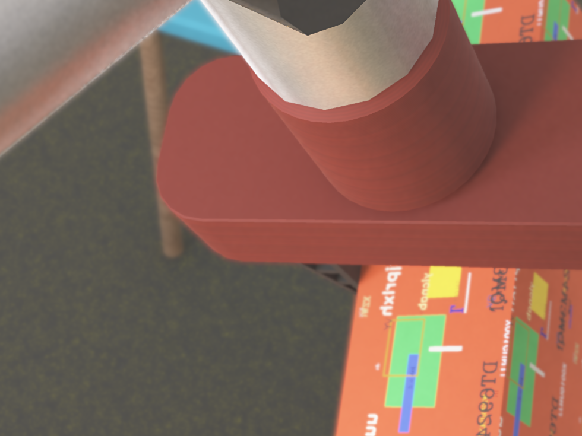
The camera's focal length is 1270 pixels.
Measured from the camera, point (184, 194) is 35.2cm away.
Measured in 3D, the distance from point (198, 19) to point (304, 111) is 118.1cm.
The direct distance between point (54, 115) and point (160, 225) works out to 29.1cm.
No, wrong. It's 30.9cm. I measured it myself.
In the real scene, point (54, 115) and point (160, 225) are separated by 30.9cm, point to point.
